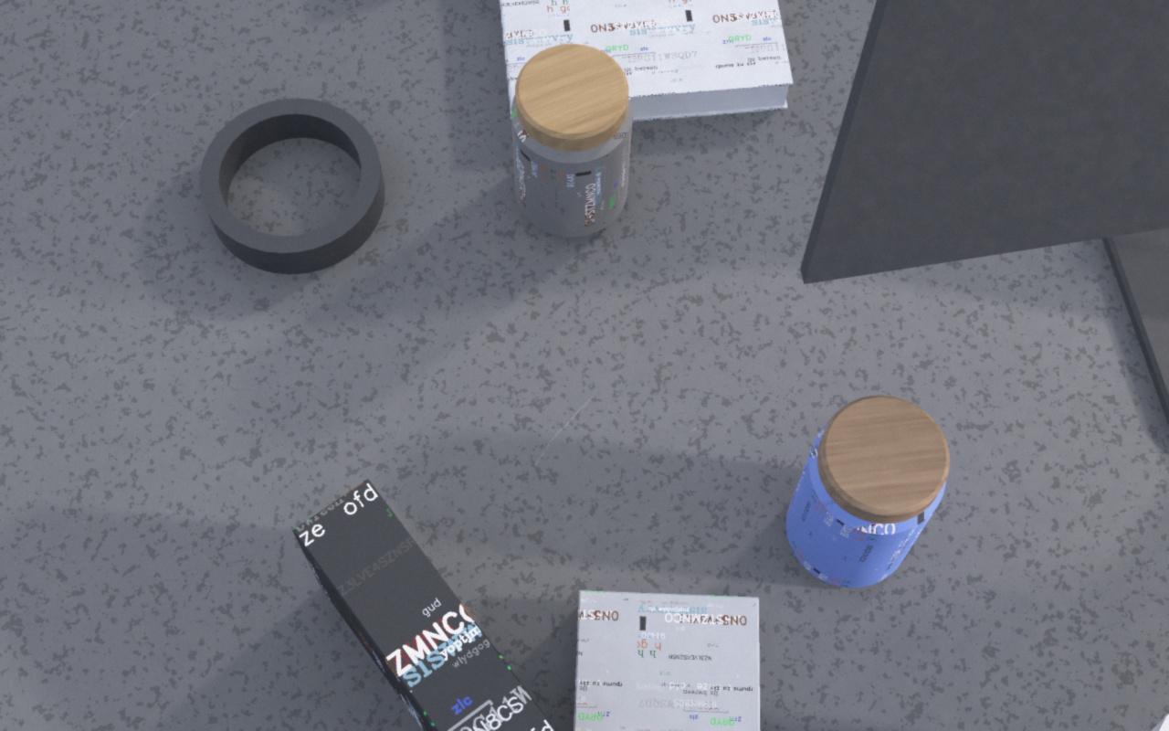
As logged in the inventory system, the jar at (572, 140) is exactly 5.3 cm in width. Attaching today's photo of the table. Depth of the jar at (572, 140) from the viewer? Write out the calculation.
True size ≈ 5.3 cm (your figure)
Opposite edges: (512, 140), (630, 140)
Size in pixels = 630 - 512 = 118 px
Focal length ≈ 1570 px
Depth = focal length × true size / size in pixels = 1570 × 5.3 / 118 = 70.5 cm
